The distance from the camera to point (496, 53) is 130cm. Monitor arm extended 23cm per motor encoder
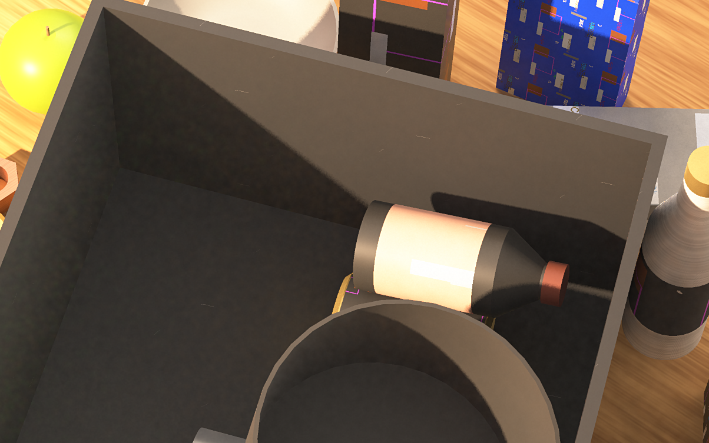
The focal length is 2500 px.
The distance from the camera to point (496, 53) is 130cm.
